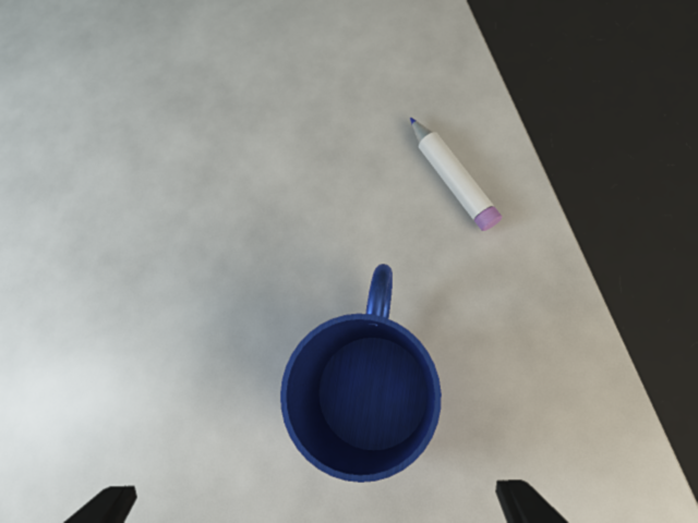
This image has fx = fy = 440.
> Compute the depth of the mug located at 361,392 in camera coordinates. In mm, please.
around 296 millimetres
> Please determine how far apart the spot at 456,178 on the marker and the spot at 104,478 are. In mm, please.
around 324 millimetres
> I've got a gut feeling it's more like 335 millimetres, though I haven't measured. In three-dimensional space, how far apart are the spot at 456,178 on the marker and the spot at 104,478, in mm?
around 324 millimetres
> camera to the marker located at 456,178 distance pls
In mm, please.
around 317 millimetres
